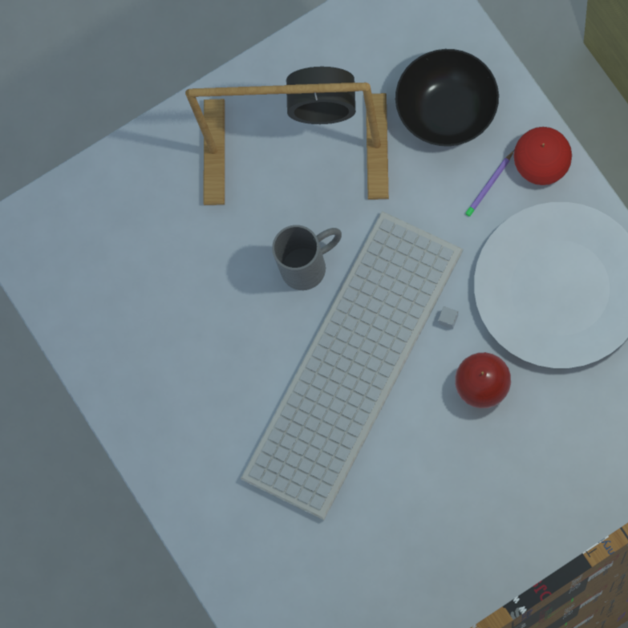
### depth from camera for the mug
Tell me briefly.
Maybe 2.81 metres.

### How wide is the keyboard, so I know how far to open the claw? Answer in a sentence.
That'd be about 0.13 metres.

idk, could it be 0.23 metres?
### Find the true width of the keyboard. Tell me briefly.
Just about 0.13 metres.

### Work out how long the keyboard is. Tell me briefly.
Around 0.43 metres, longest side.

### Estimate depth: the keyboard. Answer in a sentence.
I'd say 2.76 metres.

